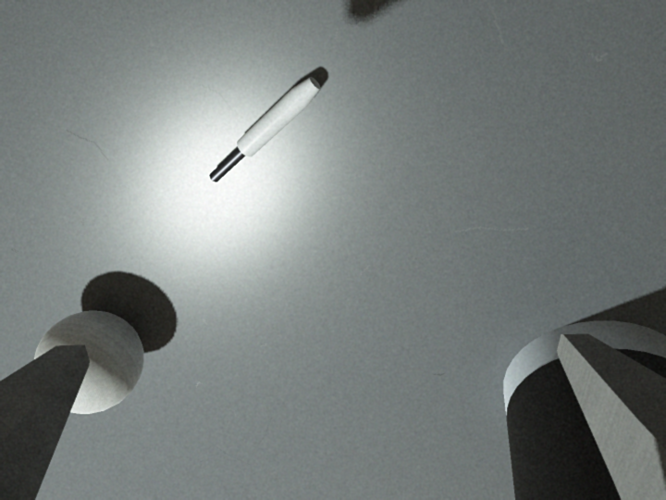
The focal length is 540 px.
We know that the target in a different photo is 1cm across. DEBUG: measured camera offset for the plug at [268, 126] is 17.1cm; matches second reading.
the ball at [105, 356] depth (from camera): 21.2cm
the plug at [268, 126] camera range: 17.1cm
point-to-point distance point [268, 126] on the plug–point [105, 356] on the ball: 11.5cm
